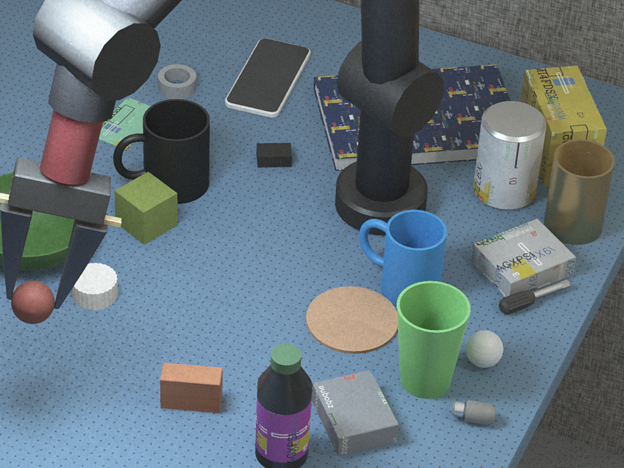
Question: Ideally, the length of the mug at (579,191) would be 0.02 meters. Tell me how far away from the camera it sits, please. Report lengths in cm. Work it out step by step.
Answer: True span: about 12.1 cm
Edge pixels: (570, 244), (587, 140)
Apparent span = sqrt((587 - 570)^2 + (244 - 140)^2) = 105 px
Focal length: about 2040 px
Depth = focal length * true span / apparent span = 2040 * 12.1 / 105 = 235.1 cm
